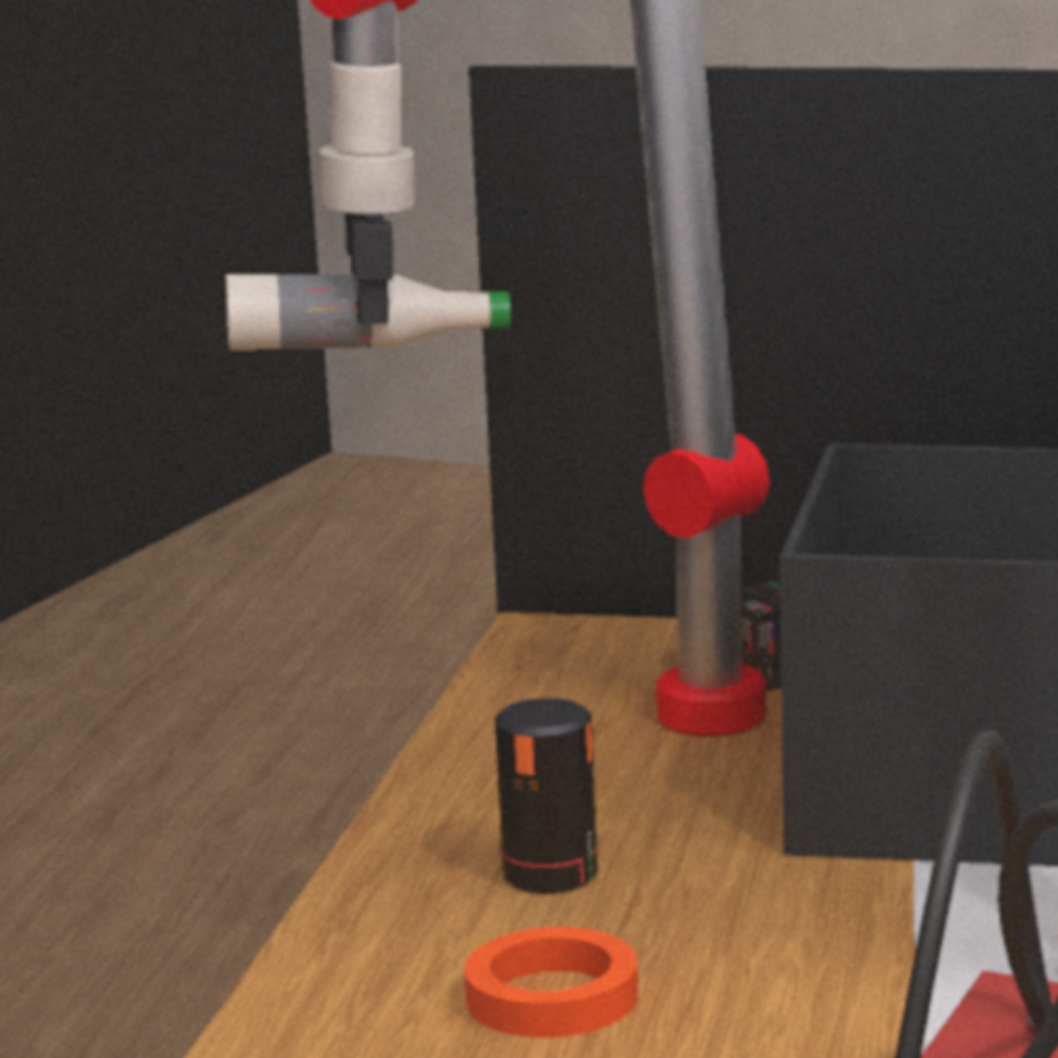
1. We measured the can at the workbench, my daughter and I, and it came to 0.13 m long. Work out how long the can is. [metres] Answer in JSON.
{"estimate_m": 0.13}
